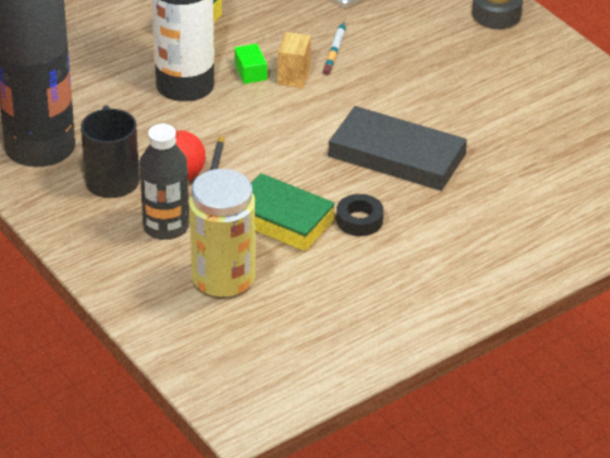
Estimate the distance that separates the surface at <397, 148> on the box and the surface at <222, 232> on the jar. 1.1ft.
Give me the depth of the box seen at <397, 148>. 8.2ft.
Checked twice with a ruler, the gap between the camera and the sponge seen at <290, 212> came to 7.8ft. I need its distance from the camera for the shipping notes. 7.8ft.
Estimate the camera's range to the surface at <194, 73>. 8.4ft.
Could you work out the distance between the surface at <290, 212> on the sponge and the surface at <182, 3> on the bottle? 1ft.
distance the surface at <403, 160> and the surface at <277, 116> 0.6ft.
